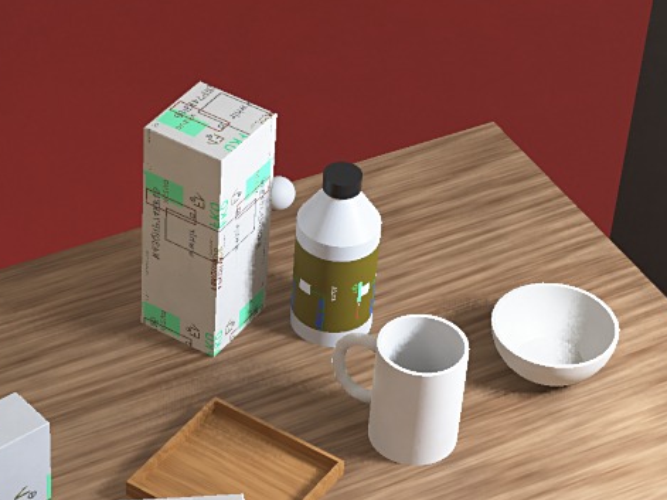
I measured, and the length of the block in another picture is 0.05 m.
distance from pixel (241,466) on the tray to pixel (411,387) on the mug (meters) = 0.14
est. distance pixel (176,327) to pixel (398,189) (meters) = 0.27
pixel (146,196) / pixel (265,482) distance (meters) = 0.23
